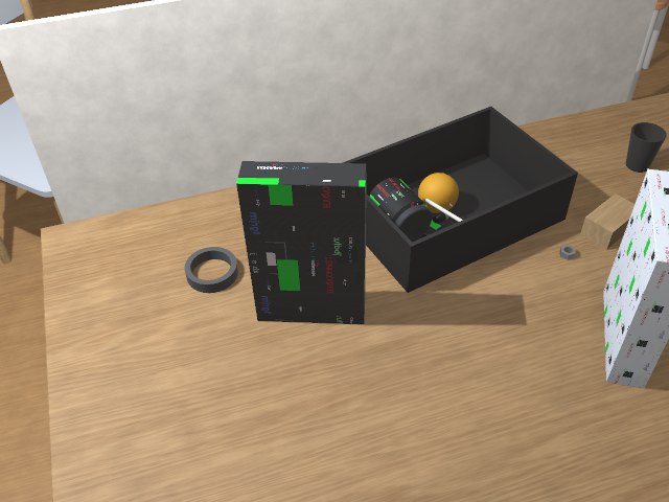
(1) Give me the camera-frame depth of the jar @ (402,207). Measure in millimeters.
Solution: 1314 millimeters
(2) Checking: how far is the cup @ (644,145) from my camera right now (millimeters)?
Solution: 1501 millimeters
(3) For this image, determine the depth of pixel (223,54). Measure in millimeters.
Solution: 1688 millimeters
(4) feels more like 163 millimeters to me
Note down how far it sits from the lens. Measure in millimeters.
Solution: 1688 millimeters
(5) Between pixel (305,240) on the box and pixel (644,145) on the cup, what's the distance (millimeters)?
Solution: 798 millimeters
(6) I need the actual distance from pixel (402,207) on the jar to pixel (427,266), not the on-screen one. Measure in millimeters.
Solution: 114 millimeters
